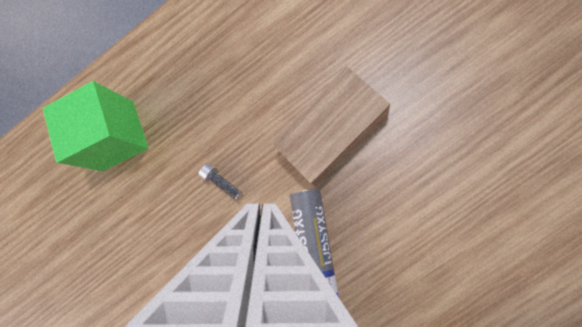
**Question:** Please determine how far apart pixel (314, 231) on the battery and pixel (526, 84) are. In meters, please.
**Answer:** 0.165 m

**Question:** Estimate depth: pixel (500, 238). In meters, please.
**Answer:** 0.217 m

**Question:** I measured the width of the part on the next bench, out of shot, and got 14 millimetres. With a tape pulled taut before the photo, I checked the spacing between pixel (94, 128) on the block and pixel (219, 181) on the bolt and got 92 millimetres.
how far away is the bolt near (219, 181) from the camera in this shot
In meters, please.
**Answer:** 0.254 m

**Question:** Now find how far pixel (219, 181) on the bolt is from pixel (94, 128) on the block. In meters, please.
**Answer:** 0.092 m

